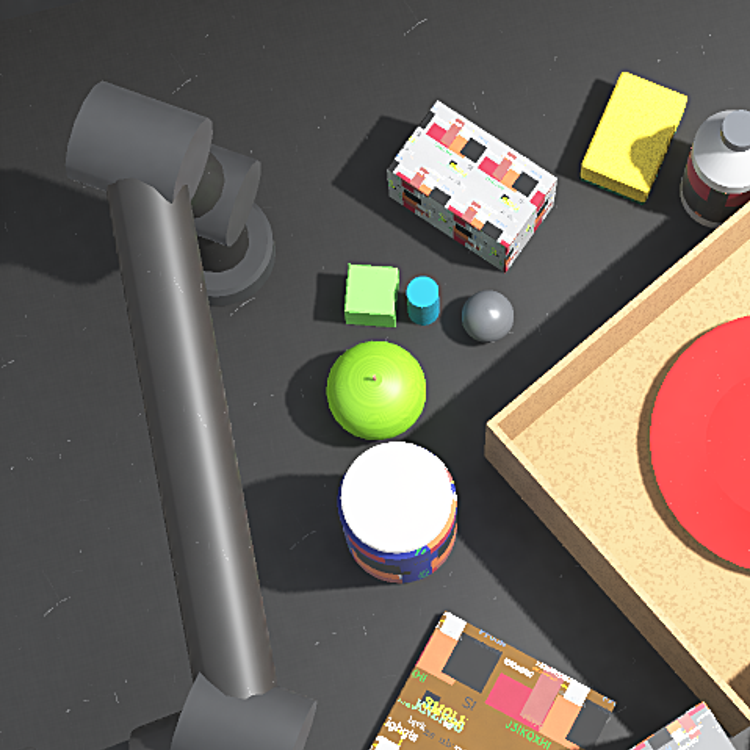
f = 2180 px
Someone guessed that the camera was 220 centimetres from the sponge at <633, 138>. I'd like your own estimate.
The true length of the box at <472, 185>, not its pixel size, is 13 centimetres.
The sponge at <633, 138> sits 180 centimetres from the camera.
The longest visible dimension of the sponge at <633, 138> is 10 centimetres.
